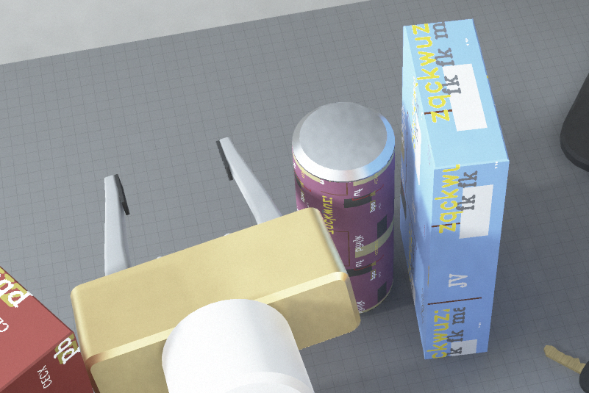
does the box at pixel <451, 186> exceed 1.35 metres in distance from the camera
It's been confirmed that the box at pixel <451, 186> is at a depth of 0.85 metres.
No.

